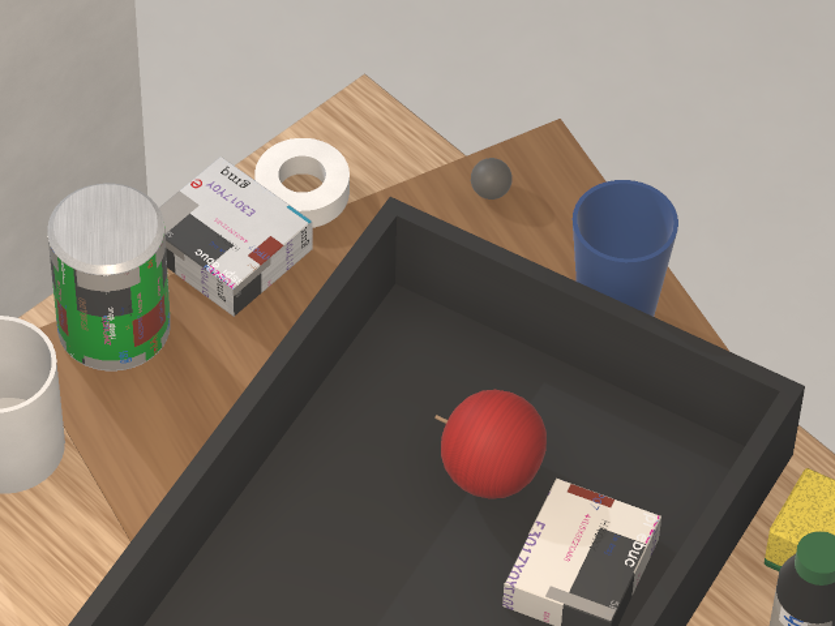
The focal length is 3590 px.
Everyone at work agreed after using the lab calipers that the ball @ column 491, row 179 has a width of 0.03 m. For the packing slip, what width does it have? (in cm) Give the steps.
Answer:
Physical size ≈ 3.0 cm (as stated)
No estimate is needed, so the answer is 3.0 cm.
